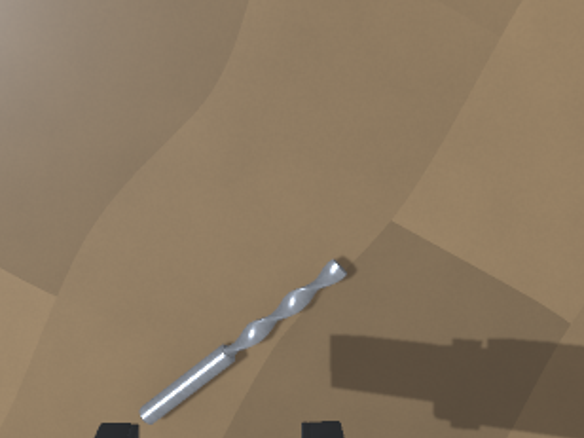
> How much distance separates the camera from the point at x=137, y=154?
18.8 cm.
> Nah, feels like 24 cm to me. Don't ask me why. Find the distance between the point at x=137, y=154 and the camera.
18.8 cm.
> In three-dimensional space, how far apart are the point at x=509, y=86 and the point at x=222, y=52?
6.1 cm.
